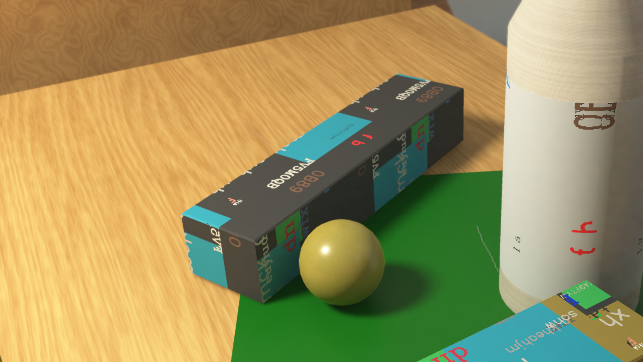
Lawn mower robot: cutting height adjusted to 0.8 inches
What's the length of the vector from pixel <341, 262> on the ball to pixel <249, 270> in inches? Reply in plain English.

It's about 1.9 inches.

